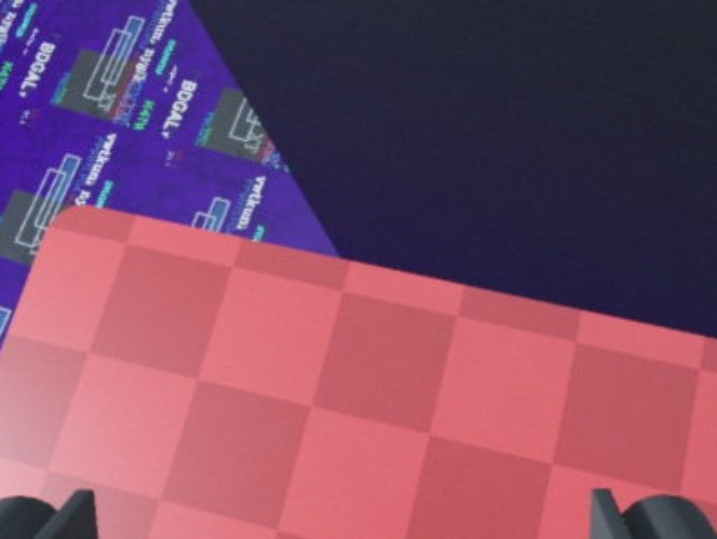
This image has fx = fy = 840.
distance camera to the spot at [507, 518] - 23 cm
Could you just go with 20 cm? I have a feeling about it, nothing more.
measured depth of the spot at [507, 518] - 23 cm
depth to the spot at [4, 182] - 130 cm
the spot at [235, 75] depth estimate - 62 cm
